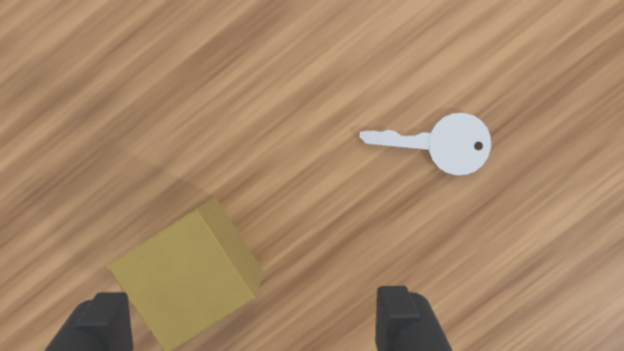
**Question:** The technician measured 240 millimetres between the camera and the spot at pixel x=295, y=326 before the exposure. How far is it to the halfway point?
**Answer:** 120 millimetres

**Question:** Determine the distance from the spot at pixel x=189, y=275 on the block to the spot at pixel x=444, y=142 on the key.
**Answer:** Approx. 119 millimetres

